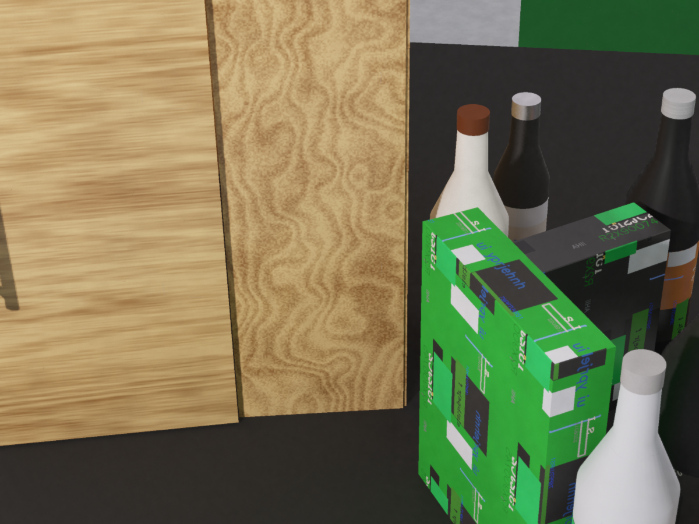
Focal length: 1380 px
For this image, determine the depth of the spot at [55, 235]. 122.2cm.
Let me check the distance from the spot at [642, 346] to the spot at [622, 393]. 38.8cm.
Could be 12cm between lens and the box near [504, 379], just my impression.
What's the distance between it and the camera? 107.5cm.
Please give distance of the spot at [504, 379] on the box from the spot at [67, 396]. 46.4cm.
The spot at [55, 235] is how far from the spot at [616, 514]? 54.4cm.
